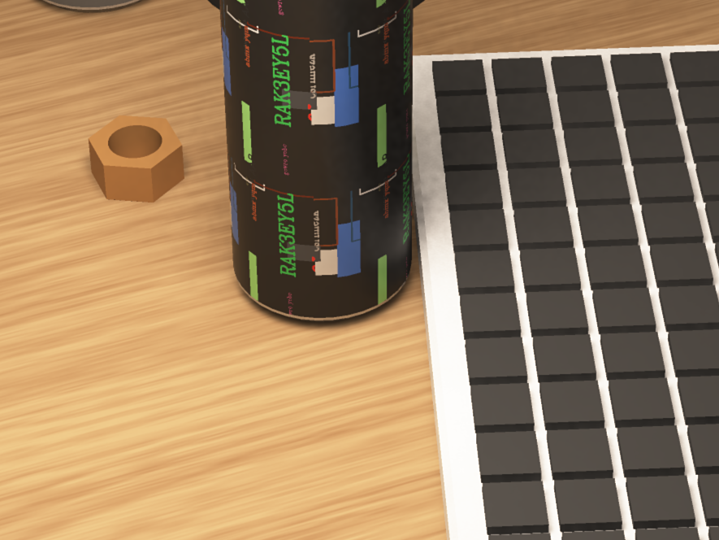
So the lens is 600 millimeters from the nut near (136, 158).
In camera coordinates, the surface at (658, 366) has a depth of 541 millimeters.
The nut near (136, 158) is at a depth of 600 millimeters.
